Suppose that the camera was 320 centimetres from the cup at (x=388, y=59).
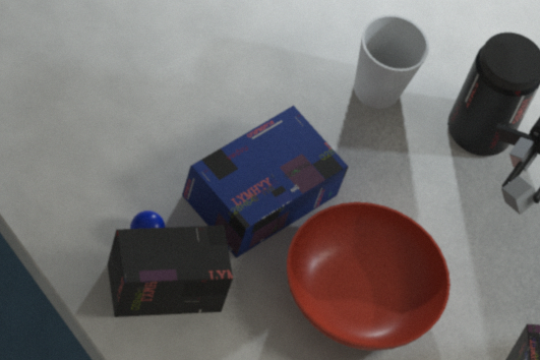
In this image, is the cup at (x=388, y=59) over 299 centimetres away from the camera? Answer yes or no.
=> Yes.
